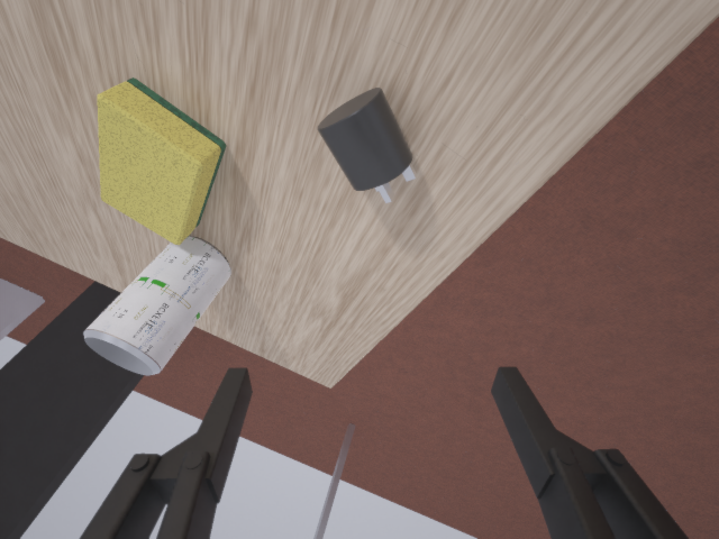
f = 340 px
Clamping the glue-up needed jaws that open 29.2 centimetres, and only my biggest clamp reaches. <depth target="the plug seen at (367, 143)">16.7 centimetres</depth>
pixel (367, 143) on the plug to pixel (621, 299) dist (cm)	108.1
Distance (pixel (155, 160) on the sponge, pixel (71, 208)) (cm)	20.7
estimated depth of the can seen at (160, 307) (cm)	27
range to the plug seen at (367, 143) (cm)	16.7
